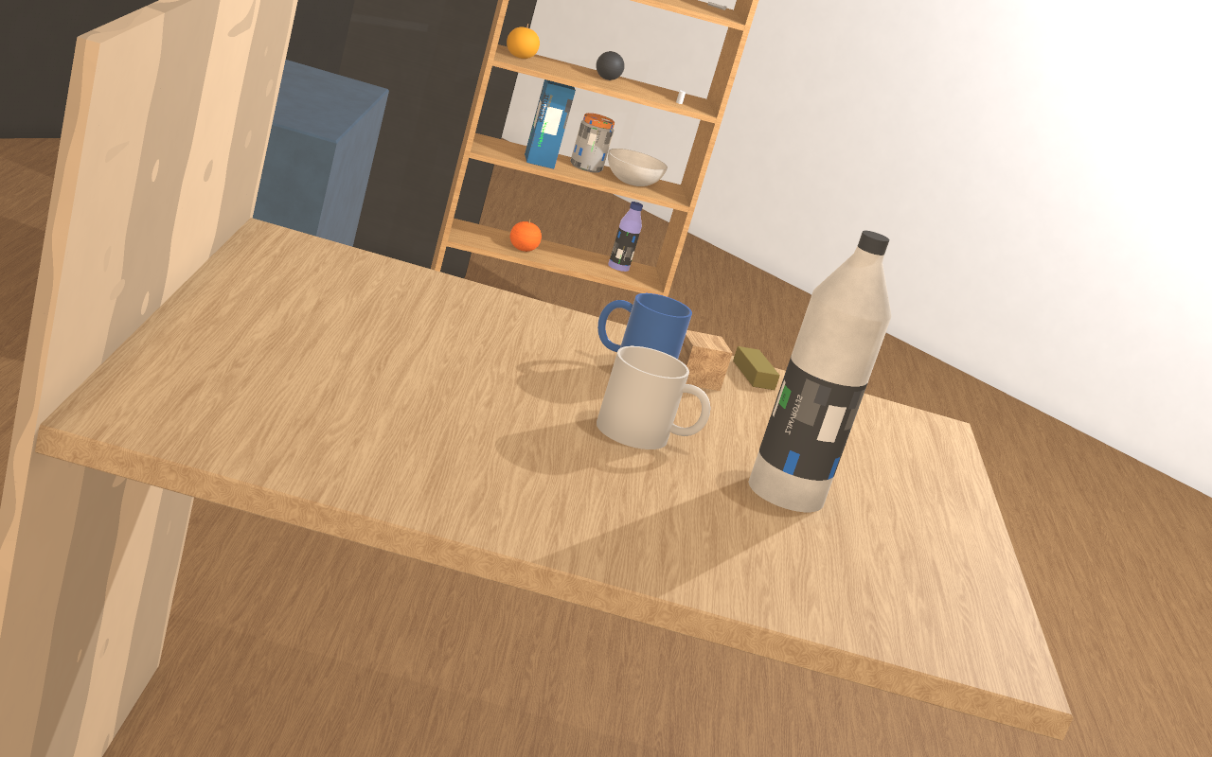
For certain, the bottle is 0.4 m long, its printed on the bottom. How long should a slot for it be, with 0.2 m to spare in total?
0.6 m
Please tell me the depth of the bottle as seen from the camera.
Approx. 2.29 m
